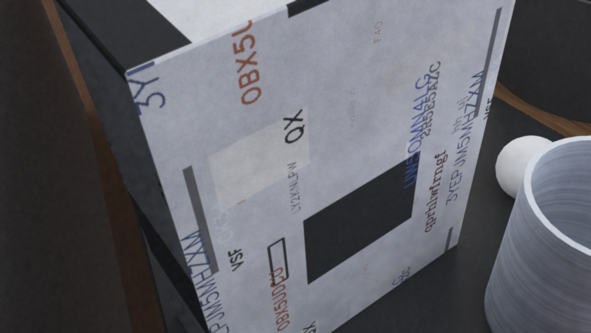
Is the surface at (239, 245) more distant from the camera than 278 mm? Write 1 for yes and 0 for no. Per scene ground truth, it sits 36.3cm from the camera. 1
